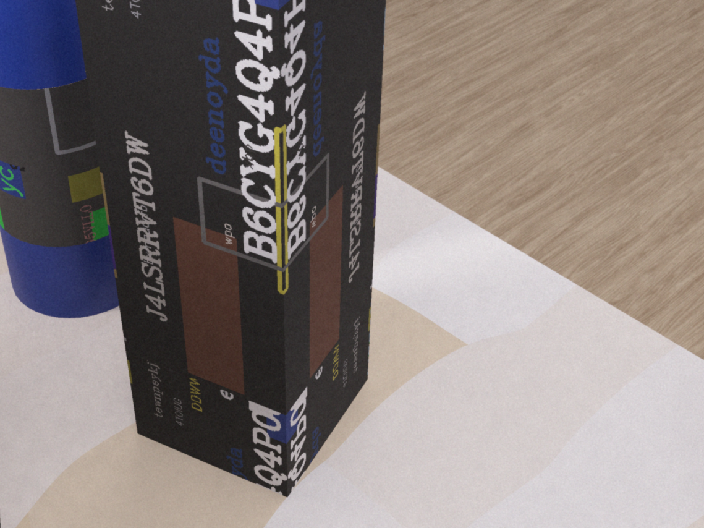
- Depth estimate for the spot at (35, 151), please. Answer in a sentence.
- The distance between the lens and the spot at (35, 151) is 0.442 meters.
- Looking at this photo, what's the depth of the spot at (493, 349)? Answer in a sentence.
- In camera coordinates, the spot at (493, 349) has a depth of 0.491 meters.
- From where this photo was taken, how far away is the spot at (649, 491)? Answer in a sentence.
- The depth of the spot at (649, 491) is 0.436 meters.
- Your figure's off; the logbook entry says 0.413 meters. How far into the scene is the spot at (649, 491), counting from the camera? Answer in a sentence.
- The camera is separated from the spot at (649, 491) by 0.413 meters.
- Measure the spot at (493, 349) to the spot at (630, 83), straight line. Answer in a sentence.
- In the real scene, the spot at (493, 349) and the spot at (630, 83) are separated by 1.741 meters, point to point.
